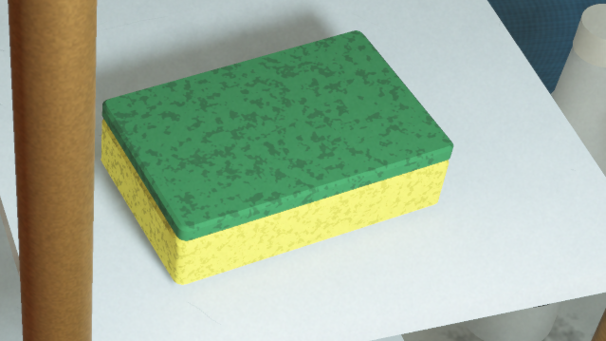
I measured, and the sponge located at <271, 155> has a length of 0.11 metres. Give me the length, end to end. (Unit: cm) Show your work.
Real span = 11.0 cm (as stated)
Answer: 11.0 cm
